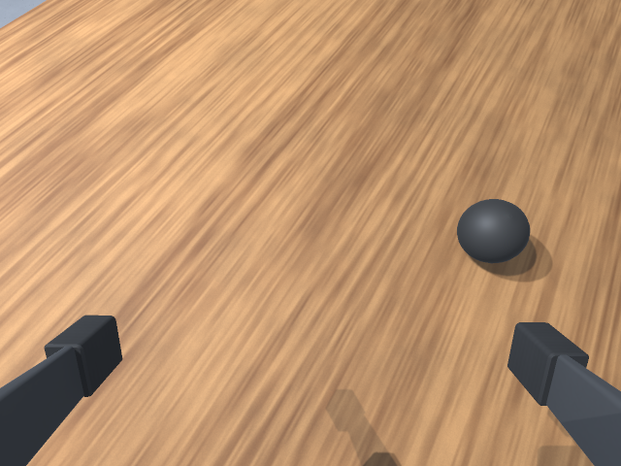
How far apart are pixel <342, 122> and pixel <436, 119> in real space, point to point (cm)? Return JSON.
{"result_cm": 8.3}
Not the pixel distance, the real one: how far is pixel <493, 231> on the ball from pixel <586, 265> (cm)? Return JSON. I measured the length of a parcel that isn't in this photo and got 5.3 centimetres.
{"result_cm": 9.6}
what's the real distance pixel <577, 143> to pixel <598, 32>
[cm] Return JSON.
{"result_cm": 16.9}
